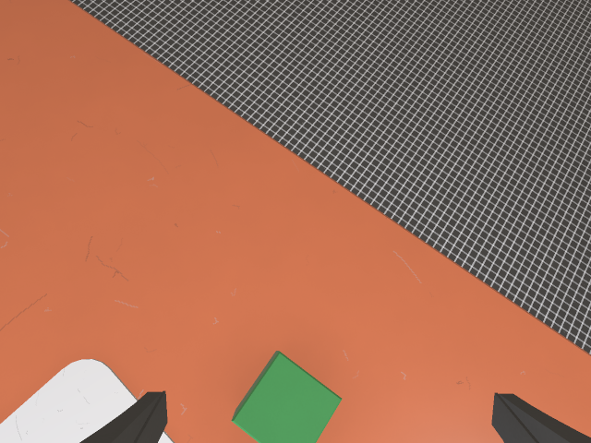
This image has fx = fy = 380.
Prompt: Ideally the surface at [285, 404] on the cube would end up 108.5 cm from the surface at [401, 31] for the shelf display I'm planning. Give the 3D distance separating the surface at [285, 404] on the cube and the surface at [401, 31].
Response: 135.6 cm

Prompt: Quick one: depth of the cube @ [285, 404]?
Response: 18.8 cm

